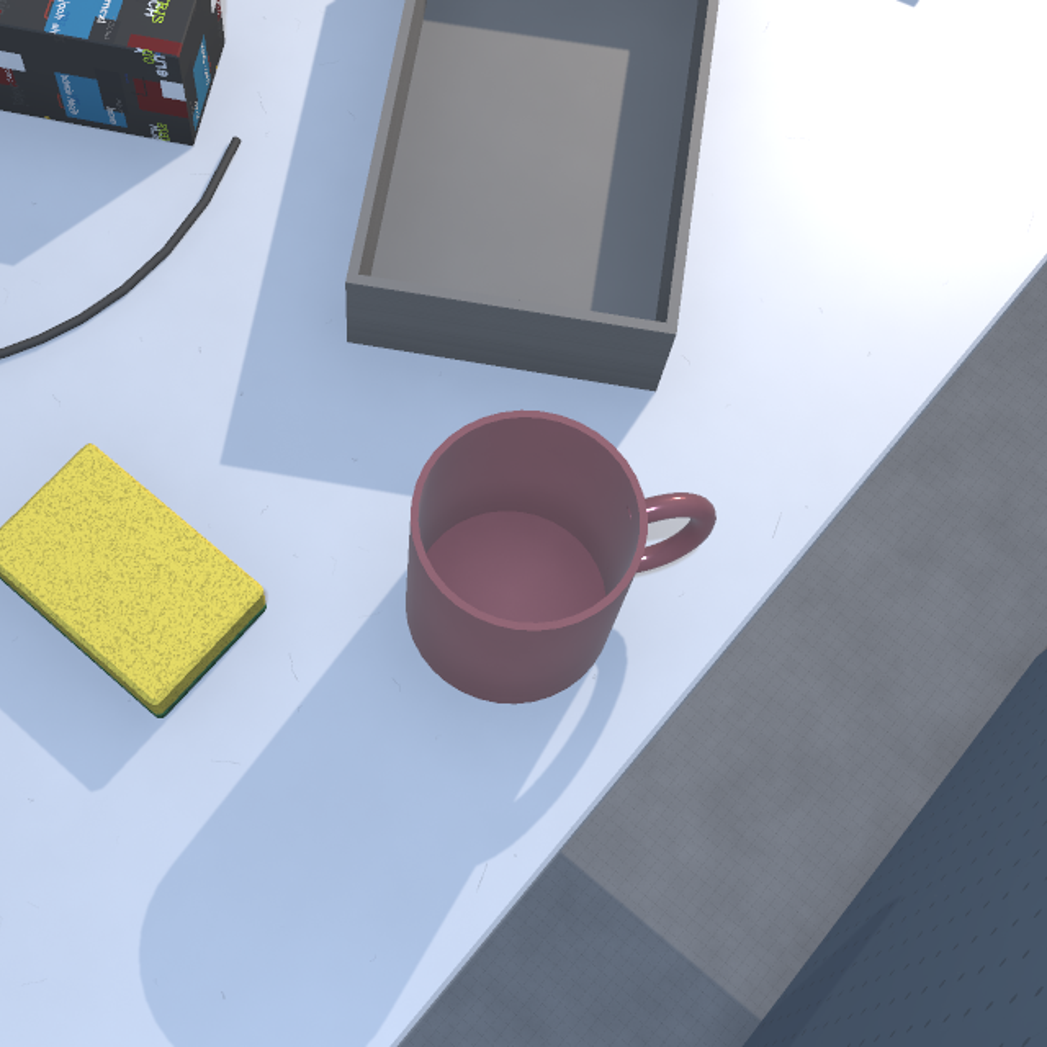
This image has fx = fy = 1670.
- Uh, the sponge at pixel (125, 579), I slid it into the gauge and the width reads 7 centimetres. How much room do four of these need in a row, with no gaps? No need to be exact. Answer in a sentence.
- That comes to 28 centimetres.
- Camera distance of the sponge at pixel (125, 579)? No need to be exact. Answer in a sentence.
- That's 71 centimetres.
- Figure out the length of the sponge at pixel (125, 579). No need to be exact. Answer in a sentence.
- It's 11 centimetres long.
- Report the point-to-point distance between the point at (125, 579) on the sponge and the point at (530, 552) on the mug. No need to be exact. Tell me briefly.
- Straight line: 18 centimetres.
